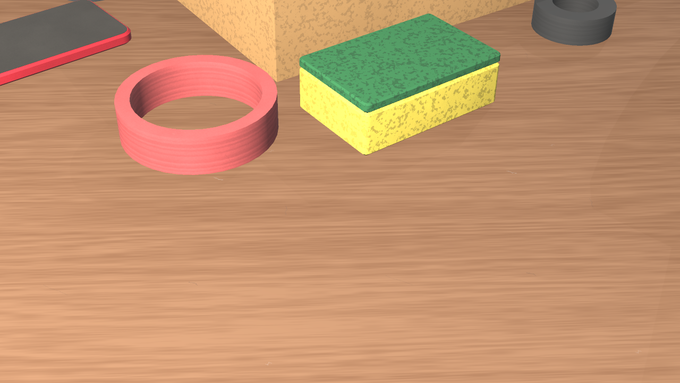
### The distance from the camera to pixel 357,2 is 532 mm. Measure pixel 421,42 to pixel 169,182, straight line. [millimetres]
~156 mm

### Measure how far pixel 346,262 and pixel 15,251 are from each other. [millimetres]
~146 mm

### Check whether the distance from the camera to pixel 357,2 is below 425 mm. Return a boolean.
False

